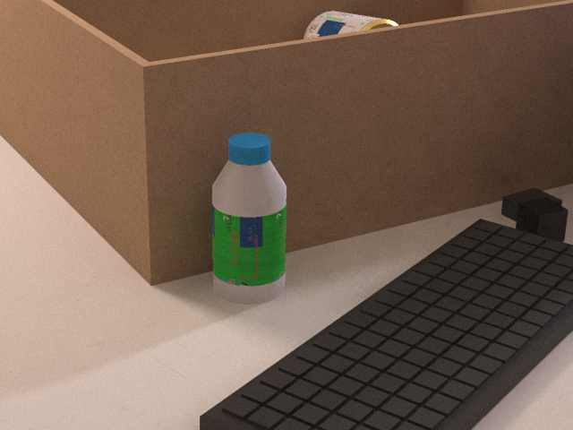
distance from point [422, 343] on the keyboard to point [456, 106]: 10.4 in
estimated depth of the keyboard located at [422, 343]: 30.6 in
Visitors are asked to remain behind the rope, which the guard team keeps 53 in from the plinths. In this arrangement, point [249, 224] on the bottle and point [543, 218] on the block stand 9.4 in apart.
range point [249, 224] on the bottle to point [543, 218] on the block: 9.4 in
